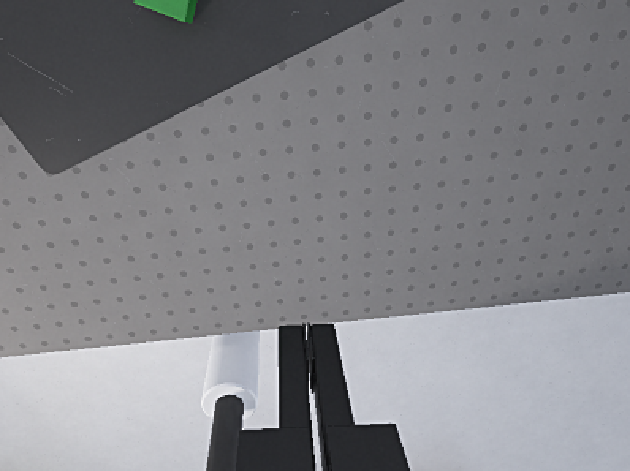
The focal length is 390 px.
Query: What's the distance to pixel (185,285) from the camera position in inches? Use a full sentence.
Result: Along the camera's viewing axis, pixel (185,285) is 21.5 inches out.
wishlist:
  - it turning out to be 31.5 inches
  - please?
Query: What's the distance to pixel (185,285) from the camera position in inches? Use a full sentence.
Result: The scene depth at pixel (185,285) is 21.5 inches.
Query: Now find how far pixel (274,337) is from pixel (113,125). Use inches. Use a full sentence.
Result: The vector from pixel (113,125) to pixel (274,337) has a length of 42.3 inches.
